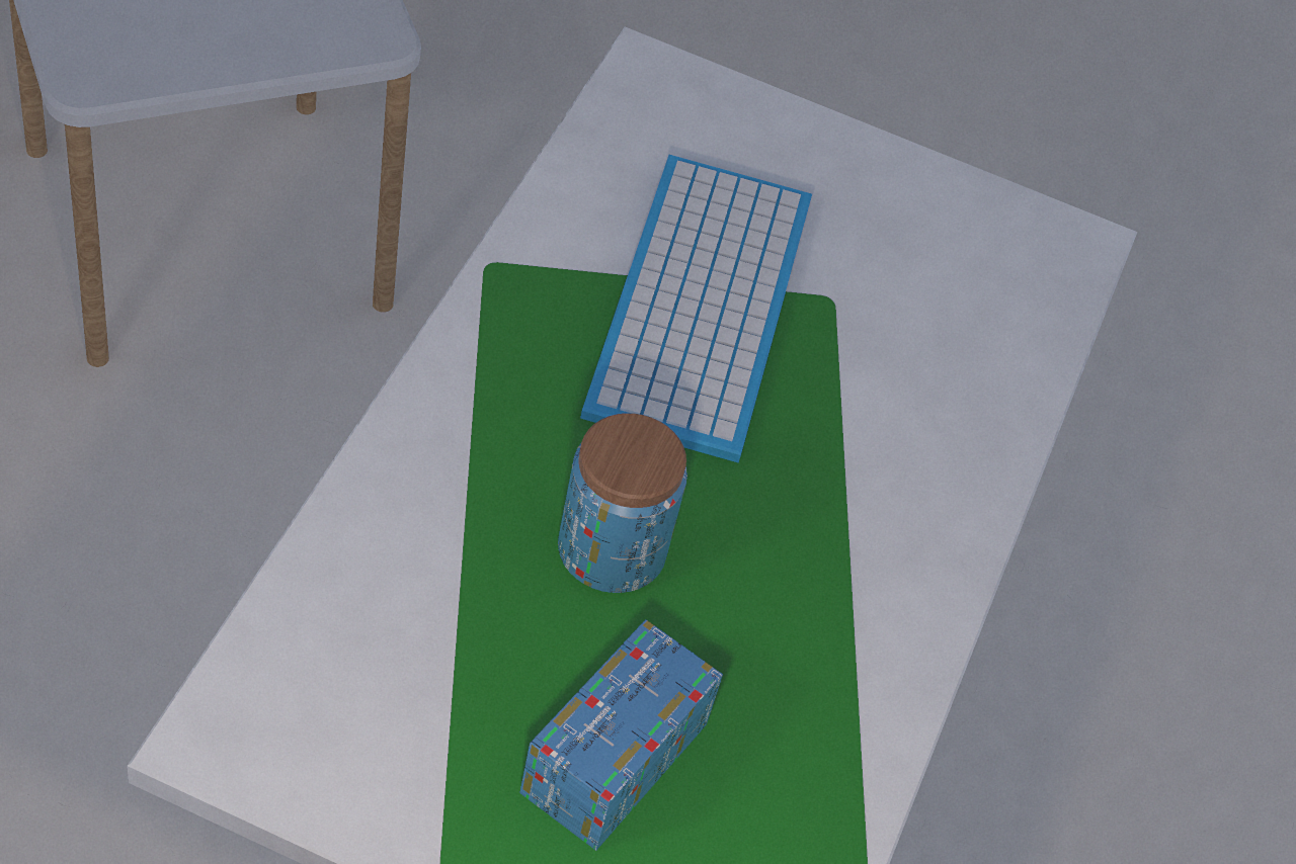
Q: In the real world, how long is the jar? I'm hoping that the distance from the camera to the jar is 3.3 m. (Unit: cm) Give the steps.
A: Depth ≈ 160.6 cm
Endpoints: (600, 590), (643, 415)
Size in pixels = √((643 - 600)² + (590 - 415)²) = 180 px
Focal length ≈ 2190 px
Actual size = depth × size in pixels / focal length = 160.6 × 180 / 2190 = 13.2 cm
